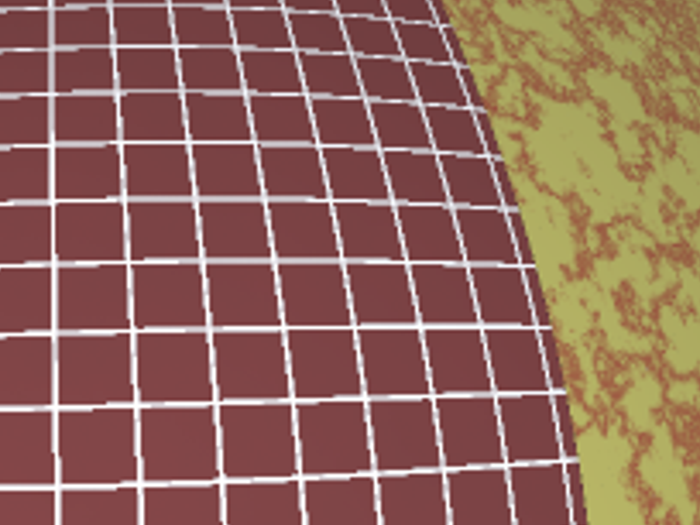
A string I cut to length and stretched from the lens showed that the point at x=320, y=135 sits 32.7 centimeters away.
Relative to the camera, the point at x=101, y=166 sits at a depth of 28.7 centimeters.
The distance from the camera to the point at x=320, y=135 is 32.7 centimeters.
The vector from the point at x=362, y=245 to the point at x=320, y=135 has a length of 5.5 centimeters.
